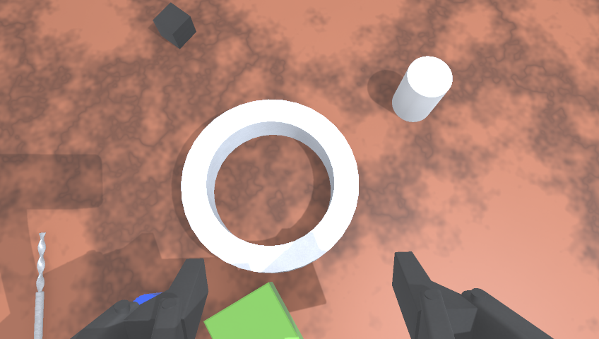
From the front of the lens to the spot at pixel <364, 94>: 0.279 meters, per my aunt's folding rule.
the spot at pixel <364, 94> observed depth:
0.279 meters.
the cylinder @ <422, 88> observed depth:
0.238 meters.
